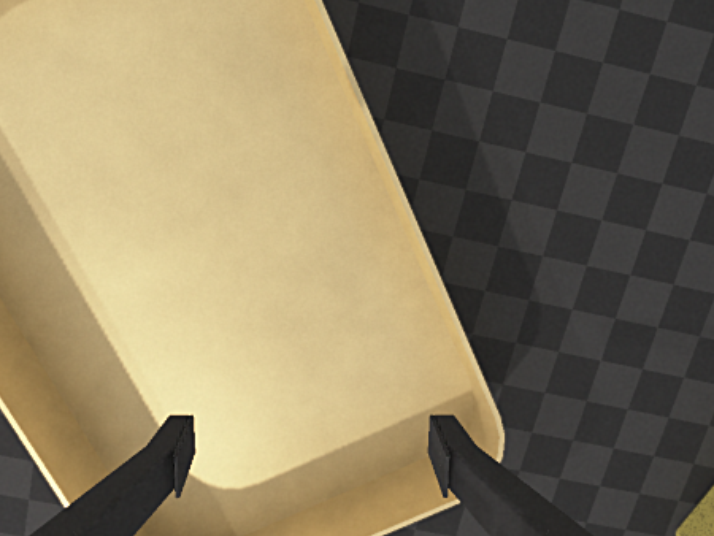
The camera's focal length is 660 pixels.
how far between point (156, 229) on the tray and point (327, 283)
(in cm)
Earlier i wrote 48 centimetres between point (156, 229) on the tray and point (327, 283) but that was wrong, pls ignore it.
~7.8 centimetres
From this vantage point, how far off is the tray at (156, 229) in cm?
~28.2 centimetres
